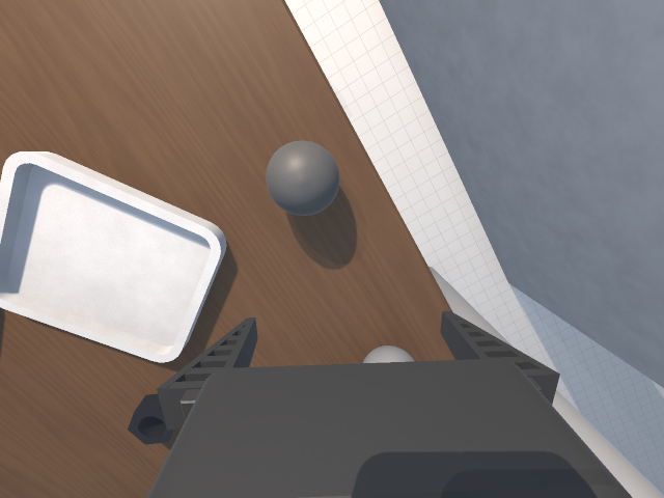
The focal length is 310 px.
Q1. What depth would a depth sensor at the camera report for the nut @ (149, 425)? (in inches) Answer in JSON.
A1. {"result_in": 9.6}

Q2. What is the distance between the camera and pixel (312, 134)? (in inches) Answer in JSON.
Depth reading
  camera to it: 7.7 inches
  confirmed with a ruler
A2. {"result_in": 7.7}

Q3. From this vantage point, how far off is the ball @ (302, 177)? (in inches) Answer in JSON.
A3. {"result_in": 6.4}

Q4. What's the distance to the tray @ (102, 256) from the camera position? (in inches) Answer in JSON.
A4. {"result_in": 8.2}

